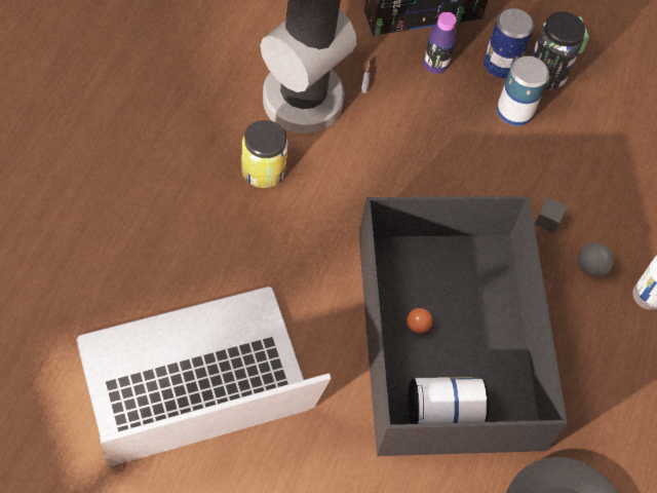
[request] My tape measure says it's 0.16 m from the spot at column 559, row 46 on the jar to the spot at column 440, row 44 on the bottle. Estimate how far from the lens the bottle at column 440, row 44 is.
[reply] Around 1.57 m.
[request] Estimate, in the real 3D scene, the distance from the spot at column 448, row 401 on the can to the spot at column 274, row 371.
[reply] Around 0.21 m.
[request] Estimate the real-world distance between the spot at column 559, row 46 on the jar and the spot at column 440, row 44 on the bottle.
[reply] 0.16 m.
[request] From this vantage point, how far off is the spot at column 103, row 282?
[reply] Around 1.42 m.
